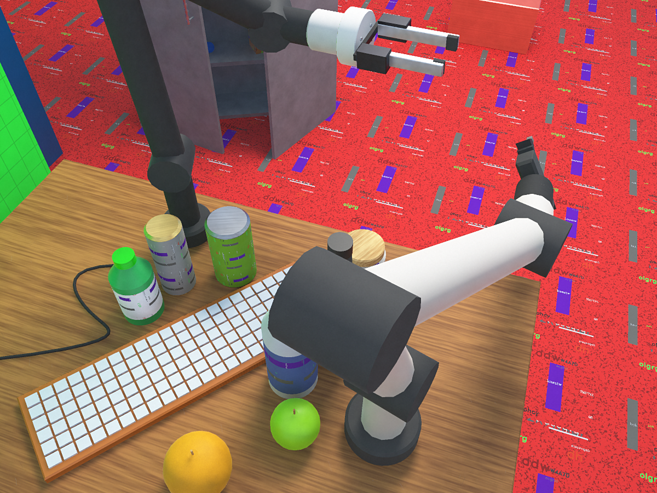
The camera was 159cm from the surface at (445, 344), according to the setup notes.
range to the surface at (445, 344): 159cm
